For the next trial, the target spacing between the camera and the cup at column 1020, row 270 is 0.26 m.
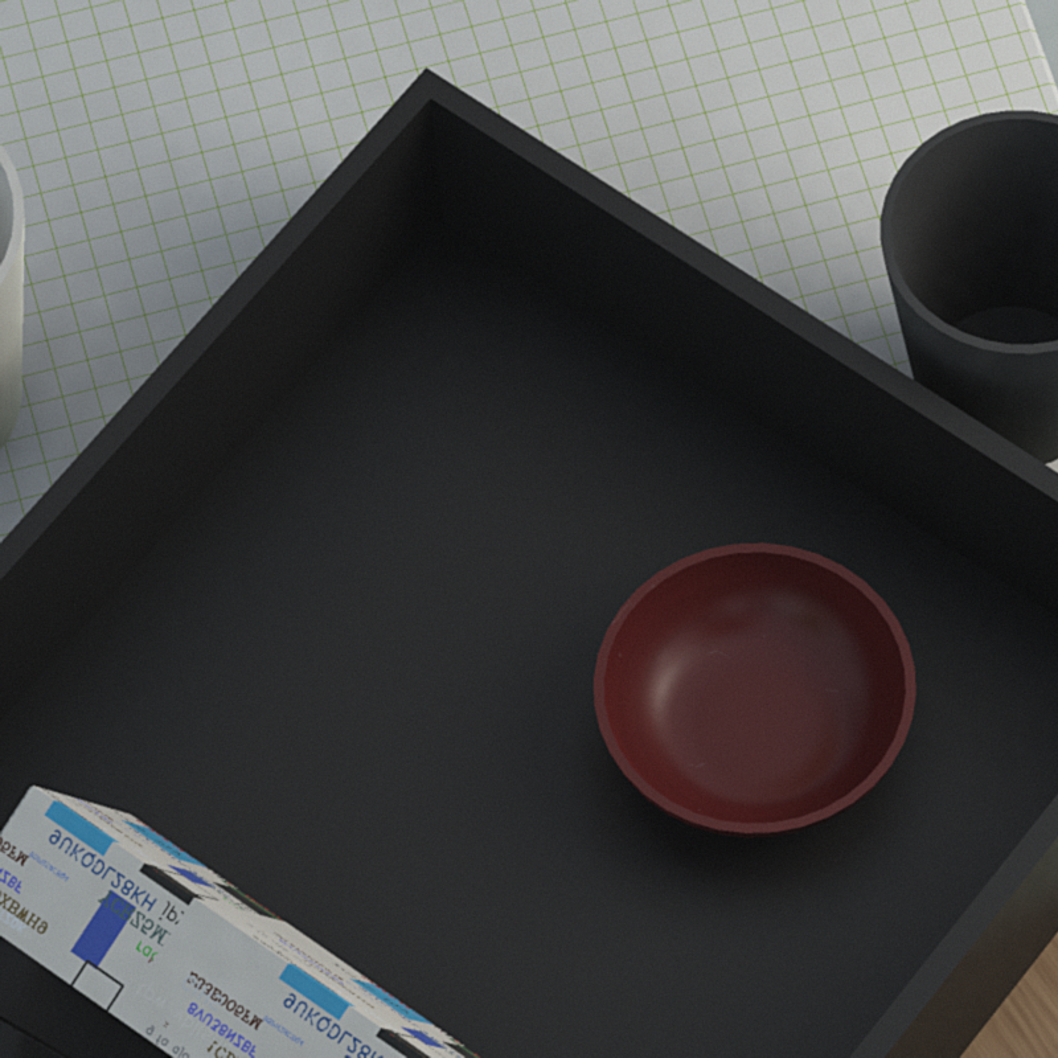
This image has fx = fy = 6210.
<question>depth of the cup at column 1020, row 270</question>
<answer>1.9 m.</answer>
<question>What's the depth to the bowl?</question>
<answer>1.85 m.</answer>
